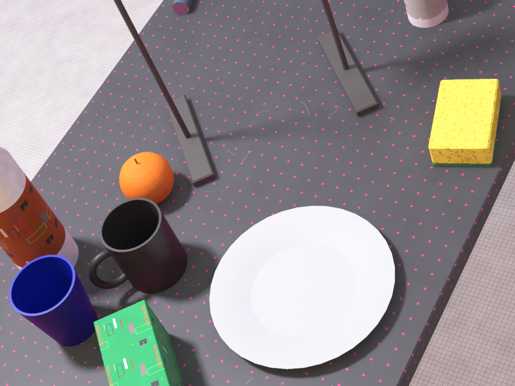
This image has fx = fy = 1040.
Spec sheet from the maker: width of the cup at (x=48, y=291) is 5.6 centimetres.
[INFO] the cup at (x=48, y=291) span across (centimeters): 5.6
